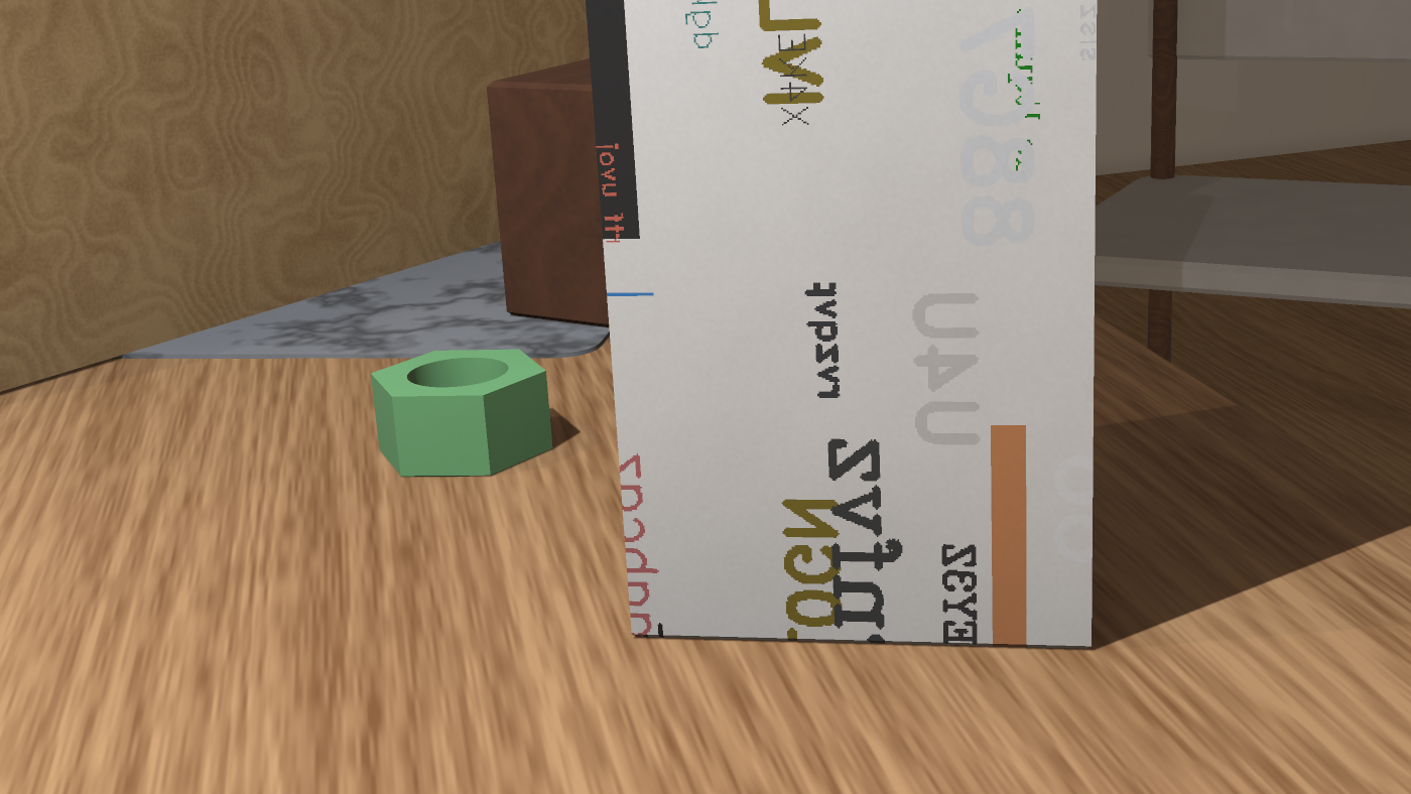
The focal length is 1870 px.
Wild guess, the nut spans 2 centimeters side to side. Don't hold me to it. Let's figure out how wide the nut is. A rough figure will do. 3 centimeters
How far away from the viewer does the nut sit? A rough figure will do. 37 centimeters
